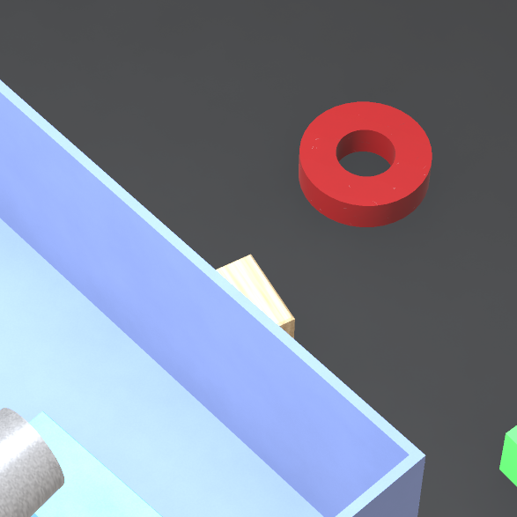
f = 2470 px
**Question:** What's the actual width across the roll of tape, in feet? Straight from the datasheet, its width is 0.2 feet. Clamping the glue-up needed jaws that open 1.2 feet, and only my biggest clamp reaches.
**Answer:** It's 0.2 feet.

